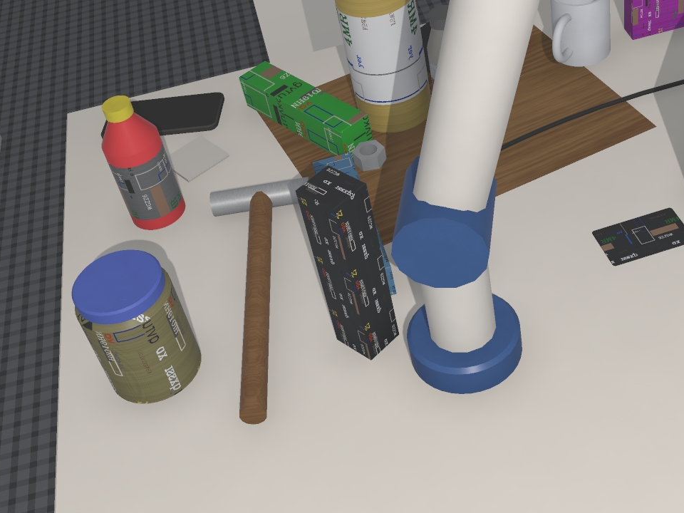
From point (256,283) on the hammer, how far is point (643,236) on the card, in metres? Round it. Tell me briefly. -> That's roughly 0.38m.
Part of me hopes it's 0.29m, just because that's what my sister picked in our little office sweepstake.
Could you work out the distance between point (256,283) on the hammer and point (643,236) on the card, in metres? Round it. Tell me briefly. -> It comes to 0.38m.
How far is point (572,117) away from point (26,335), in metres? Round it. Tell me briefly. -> My estimate is 1.44m.
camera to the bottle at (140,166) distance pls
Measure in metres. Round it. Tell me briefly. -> Its depth is about 1.14m.
